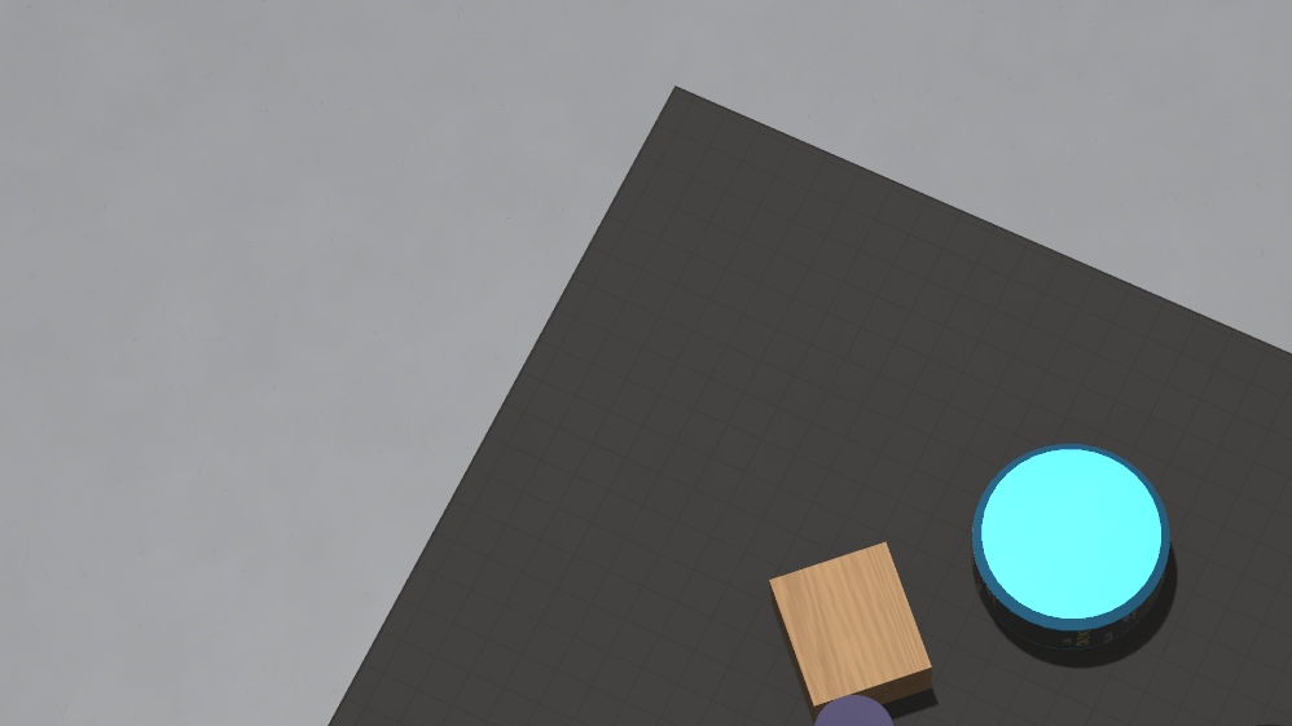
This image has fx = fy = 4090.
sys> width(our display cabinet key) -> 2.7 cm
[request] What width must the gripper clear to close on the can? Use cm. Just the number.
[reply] 8
